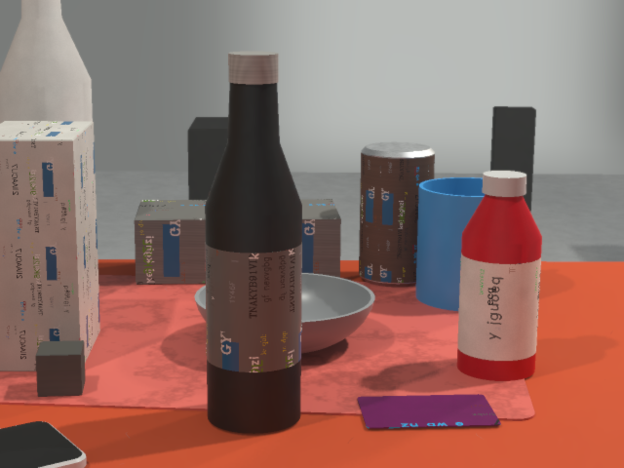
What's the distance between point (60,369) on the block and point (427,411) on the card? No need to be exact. 0.24 m.
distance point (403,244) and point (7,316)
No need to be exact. 0.37 m.
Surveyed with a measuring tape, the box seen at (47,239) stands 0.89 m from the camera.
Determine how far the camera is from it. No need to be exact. 0.89 m.
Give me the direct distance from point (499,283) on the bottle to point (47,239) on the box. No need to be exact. 0.34 m.
